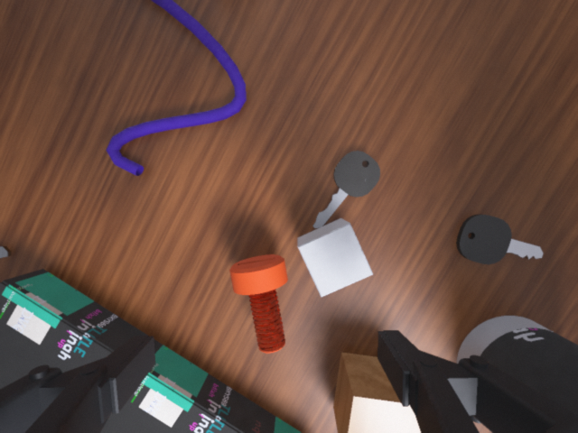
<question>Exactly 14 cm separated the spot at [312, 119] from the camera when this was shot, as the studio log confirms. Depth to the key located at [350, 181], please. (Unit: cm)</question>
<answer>14</answer>
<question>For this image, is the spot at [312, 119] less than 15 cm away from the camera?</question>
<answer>Yes</answer>
